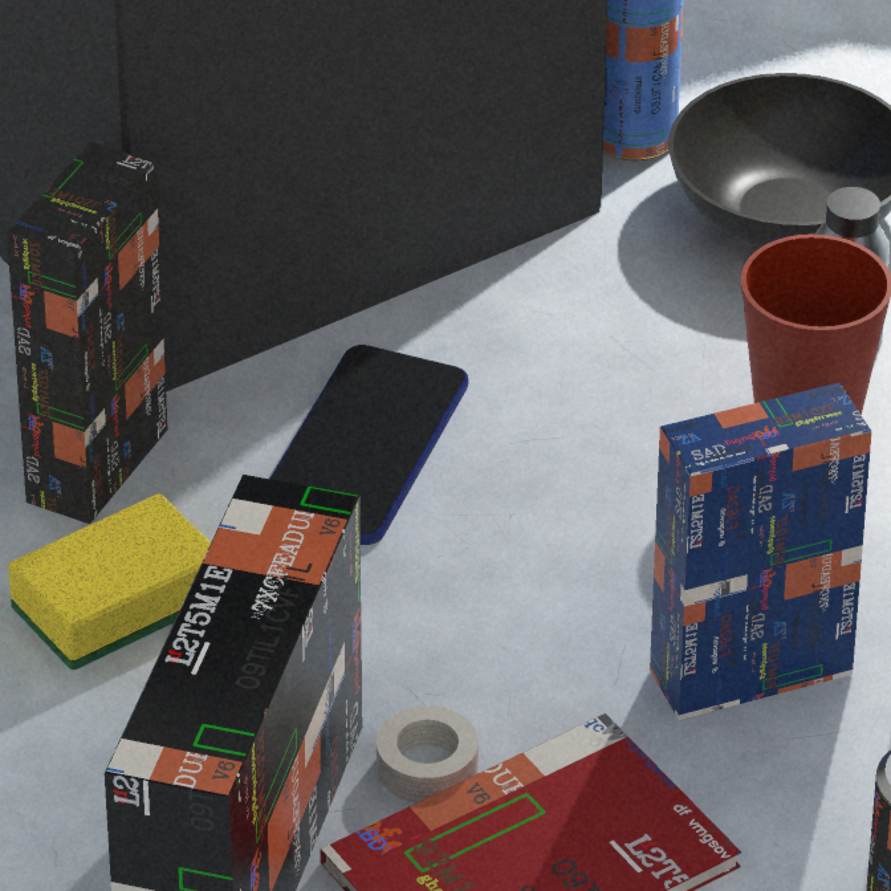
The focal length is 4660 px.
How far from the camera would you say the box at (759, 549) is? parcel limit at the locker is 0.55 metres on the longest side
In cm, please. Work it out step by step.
Real size ≈ 10.8 cm
Opposite edges: (656, 547), (861, 555)
Size in the image = sqrt((861 - 656)^2 + (555 - 547)^2) = 205 px
Distance from the camera = focal length * real size / size in the image = 4660 * 10.8 / 205 = 245.5 cm
